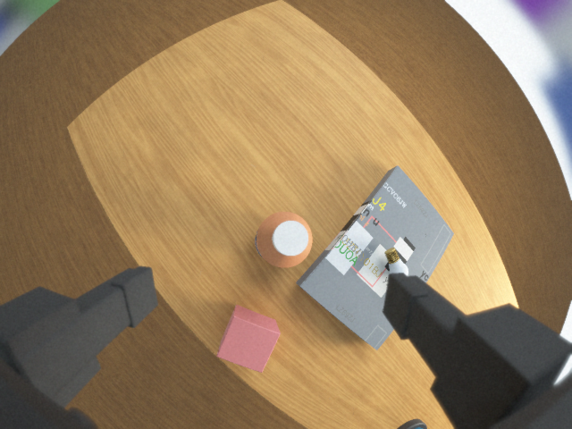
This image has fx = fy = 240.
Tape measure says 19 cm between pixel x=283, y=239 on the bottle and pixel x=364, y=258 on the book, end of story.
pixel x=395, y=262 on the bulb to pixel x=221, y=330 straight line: 31 cm
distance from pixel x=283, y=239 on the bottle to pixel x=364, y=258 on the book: 19 cm
